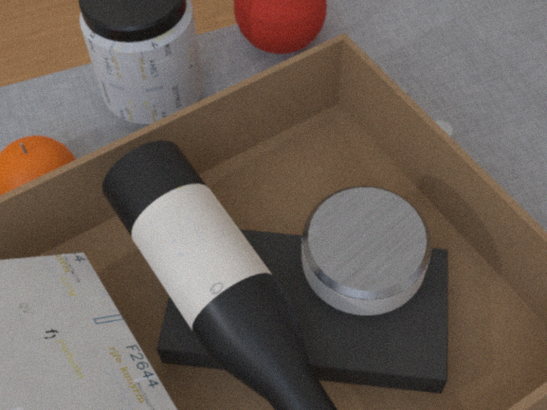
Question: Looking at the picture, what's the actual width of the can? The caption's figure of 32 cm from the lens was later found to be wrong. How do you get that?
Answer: Depth ≈ 48.0 cm
Edge pixels: (302, 250), (430, 250)
Span in the image = 430 - 302 = 128 px
Focal length ≈ 740 px
True span = depth * span in the image / focal length = 48.0 * 128 / 740 = 8.3 cm
